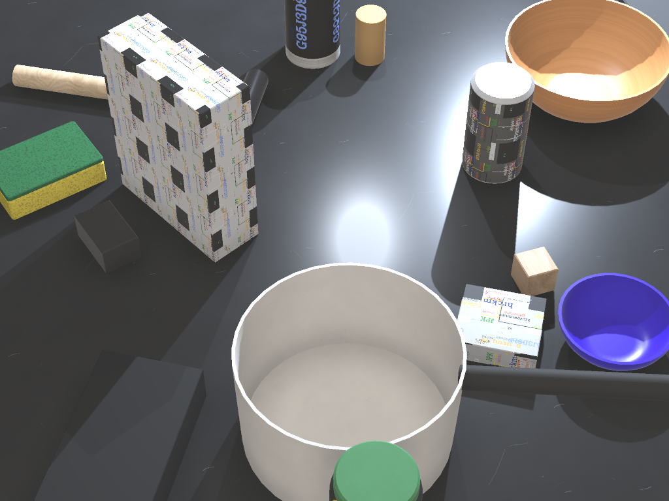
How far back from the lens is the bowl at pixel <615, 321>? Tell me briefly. 1226 mm from the camera.
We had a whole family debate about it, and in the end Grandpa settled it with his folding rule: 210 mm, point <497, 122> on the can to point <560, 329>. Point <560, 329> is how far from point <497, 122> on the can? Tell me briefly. According to the information above, 210 mm.
